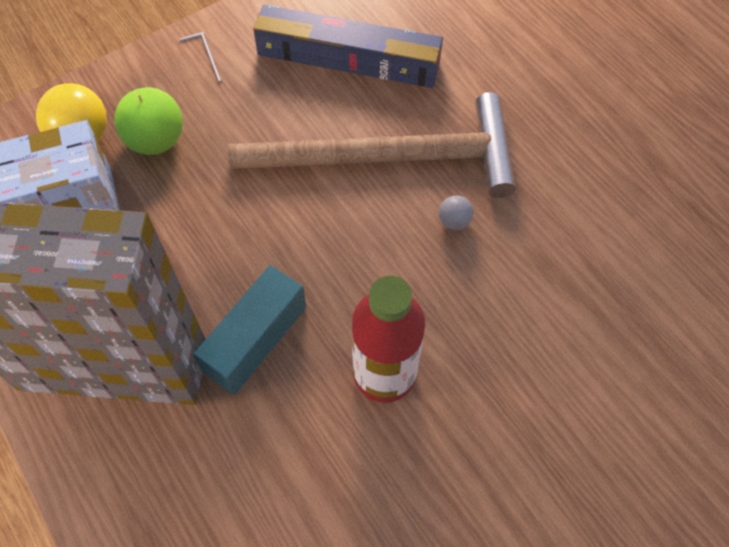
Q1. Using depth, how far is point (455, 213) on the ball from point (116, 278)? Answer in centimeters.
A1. 35

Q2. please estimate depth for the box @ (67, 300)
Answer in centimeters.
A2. 49.7

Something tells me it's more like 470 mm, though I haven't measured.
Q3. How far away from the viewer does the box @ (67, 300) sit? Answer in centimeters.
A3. 49.7

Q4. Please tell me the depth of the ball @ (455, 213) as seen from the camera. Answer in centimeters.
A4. 73.4

